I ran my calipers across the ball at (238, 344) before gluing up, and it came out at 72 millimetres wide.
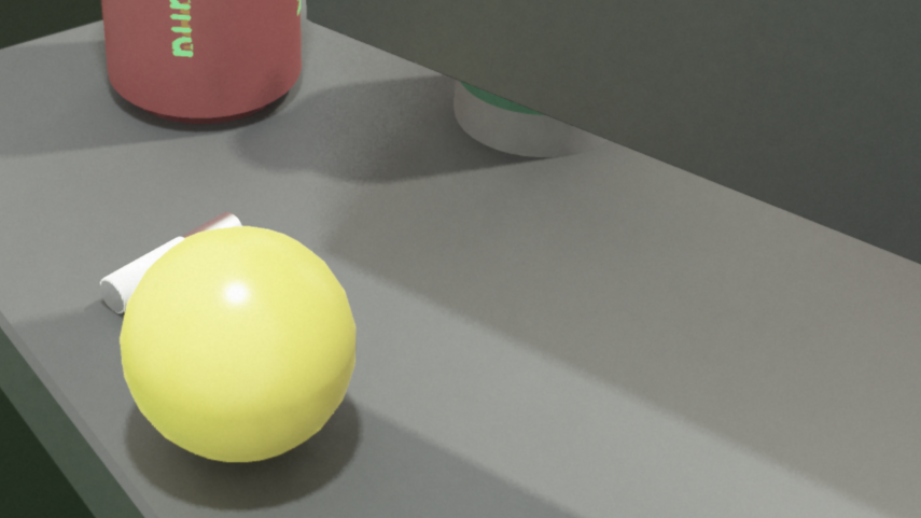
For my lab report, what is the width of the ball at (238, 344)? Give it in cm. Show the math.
Actual size = 7.2 cm (your figure)
Answer: 7.2 cm
